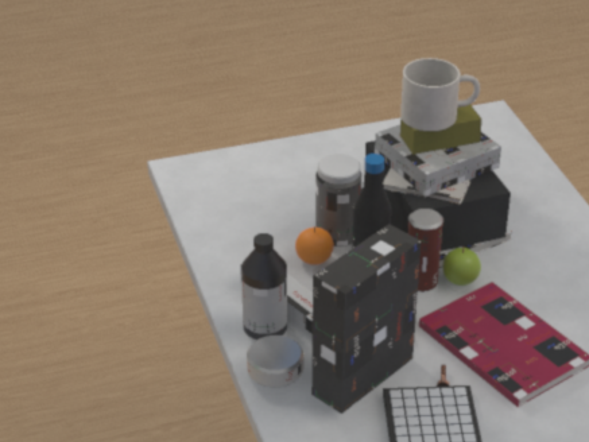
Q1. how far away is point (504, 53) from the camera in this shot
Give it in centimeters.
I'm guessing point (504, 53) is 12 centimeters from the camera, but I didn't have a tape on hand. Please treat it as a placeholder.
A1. About 428 centimeters from the camera.

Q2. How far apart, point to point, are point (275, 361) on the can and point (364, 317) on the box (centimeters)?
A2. Roughly 18 centimeters in a straight line.

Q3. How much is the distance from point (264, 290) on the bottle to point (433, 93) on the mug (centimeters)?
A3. About 42 centimeters, straight-line.

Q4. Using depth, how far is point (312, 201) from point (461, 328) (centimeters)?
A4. My estimate is 42 centimeters.

